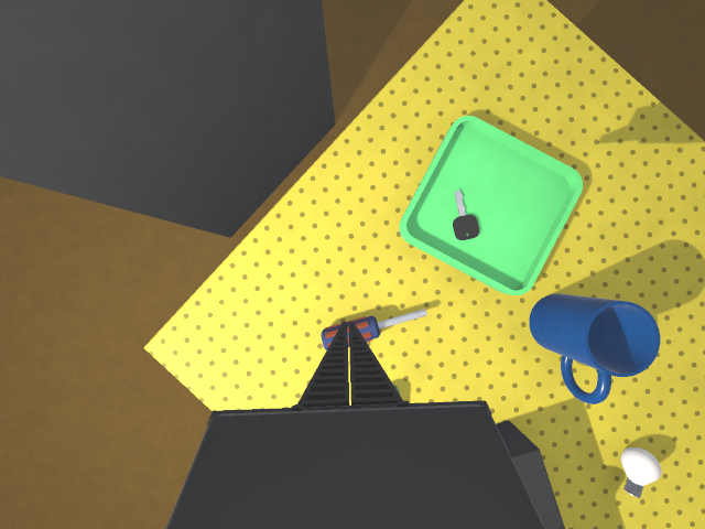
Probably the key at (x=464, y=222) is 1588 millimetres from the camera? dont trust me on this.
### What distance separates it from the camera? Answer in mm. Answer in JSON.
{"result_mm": 341}

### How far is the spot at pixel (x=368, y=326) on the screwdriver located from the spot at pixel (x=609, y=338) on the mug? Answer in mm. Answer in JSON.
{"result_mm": 244}

